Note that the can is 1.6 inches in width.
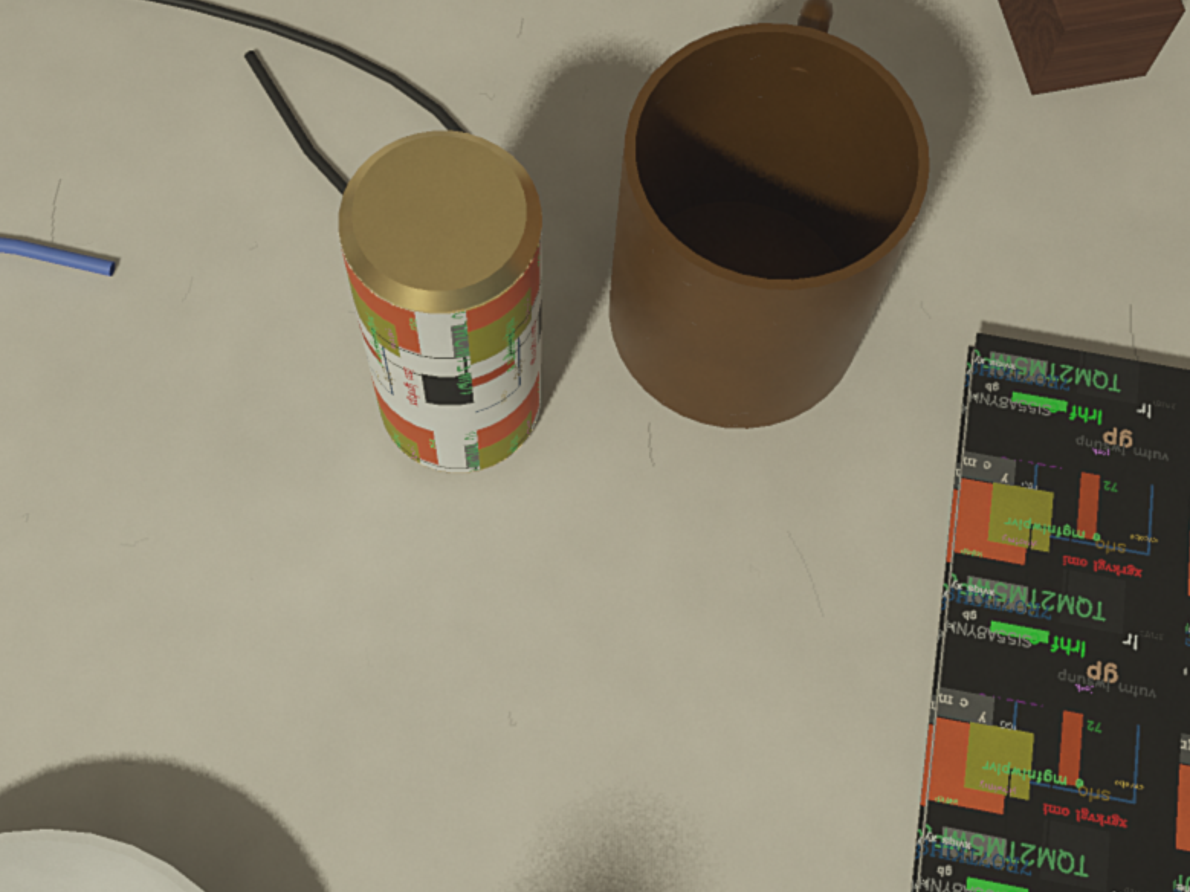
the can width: 1.6 inches
